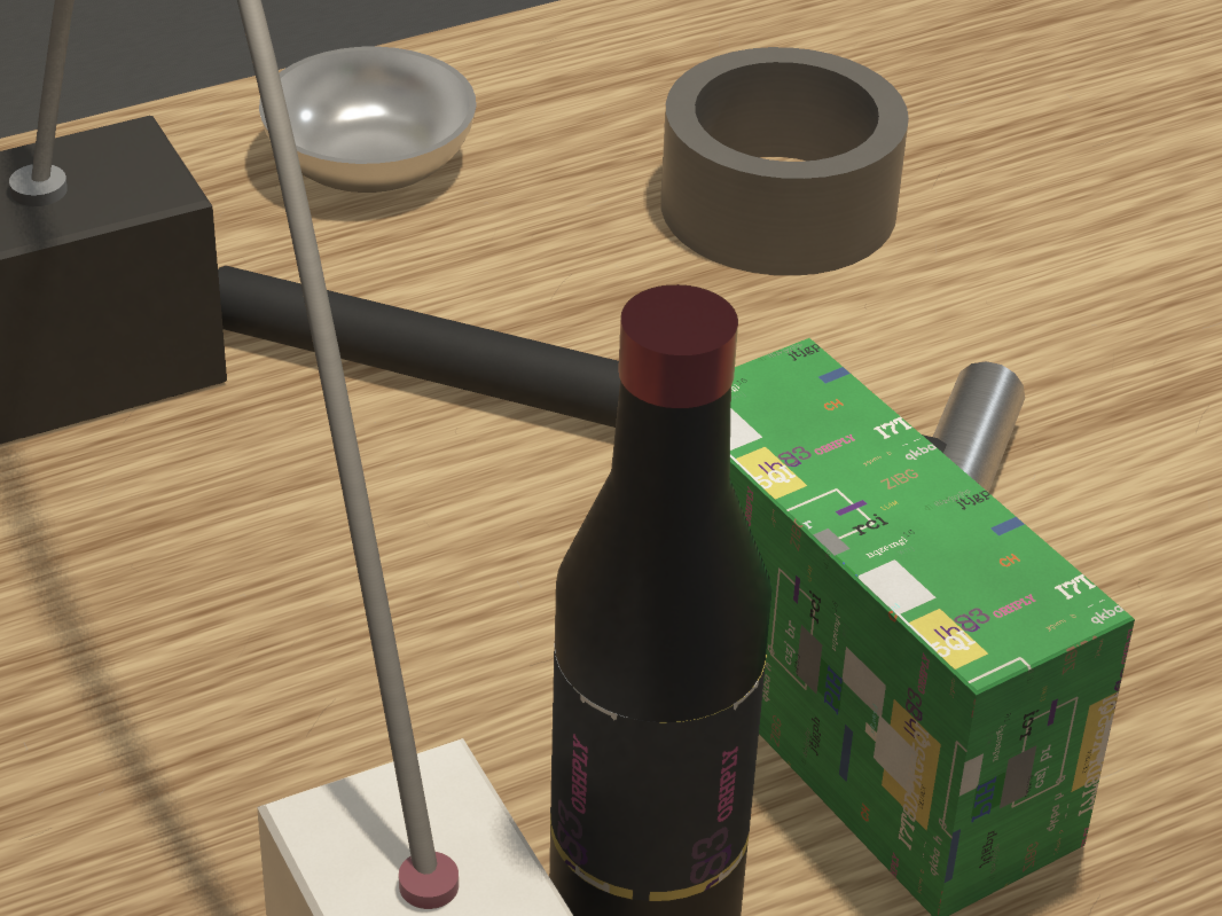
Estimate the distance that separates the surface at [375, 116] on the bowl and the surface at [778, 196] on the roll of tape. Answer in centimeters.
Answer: 20.3 centimeters
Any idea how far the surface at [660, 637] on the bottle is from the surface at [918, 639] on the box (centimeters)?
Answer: 10.1 centimeters
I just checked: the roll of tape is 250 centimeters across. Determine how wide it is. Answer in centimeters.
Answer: 250 centimeters can't be right. It looks like about 9.7 centimeters.
